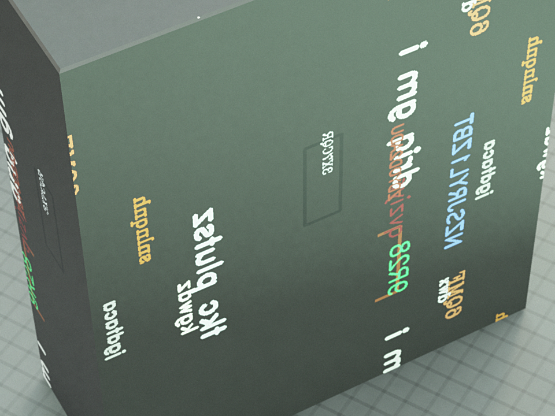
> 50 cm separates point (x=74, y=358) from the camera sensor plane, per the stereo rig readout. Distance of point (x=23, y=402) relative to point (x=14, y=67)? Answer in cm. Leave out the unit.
13.8
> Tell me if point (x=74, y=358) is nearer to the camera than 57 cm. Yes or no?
yes
